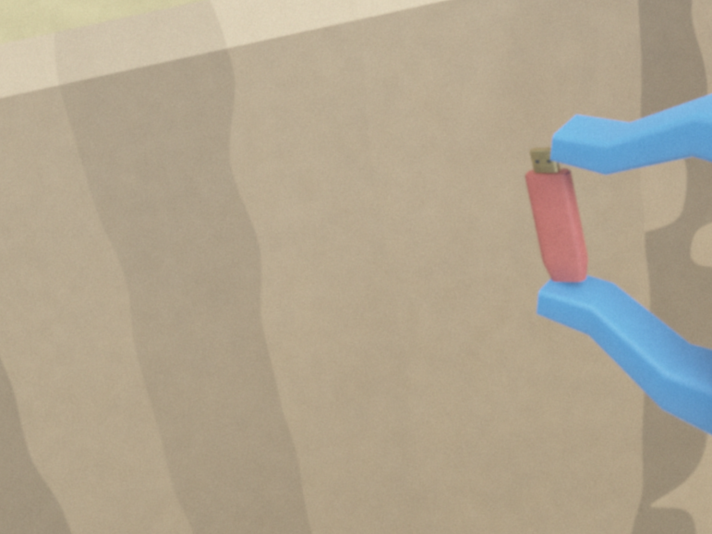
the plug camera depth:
0.655 m
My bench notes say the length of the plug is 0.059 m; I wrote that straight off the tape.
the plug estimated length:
0.059 m
